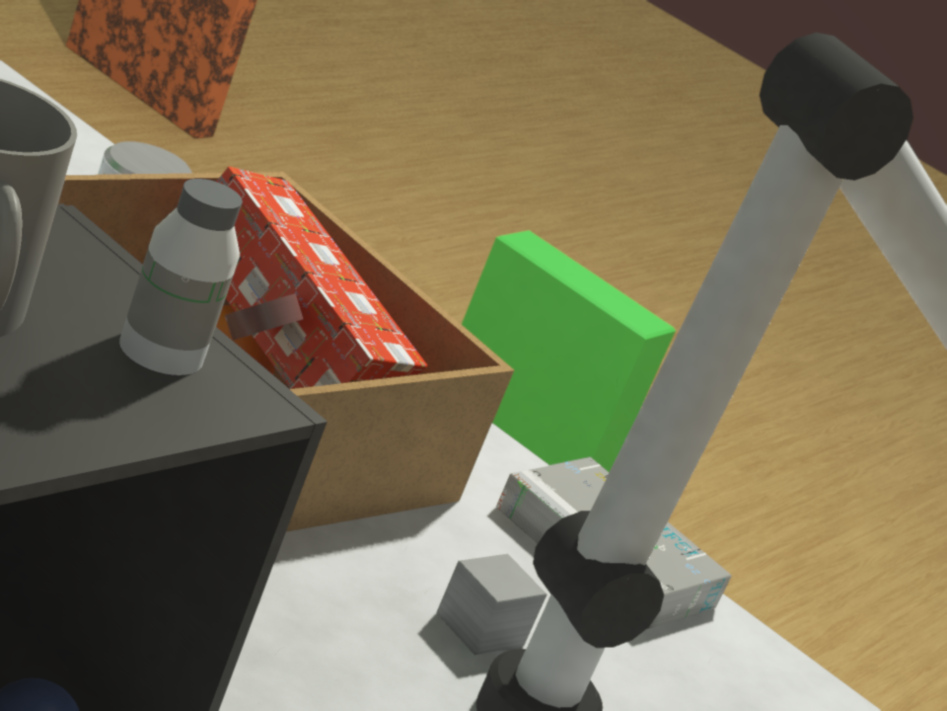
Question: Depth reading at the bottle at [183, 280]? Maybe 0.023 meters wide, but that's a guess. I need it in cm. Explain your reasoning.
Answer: Physical span ≈ 4.4 cm
Edge pixels: (144, 262), (227, 290)
Span in the image = √((227 - 144)² + (290 - 262)²) = 88 px
Focal length ≈ 2020 px
Depth = focal length × physical span / span in the image = 2020 × 4.4 / 88 = 101.0 cm
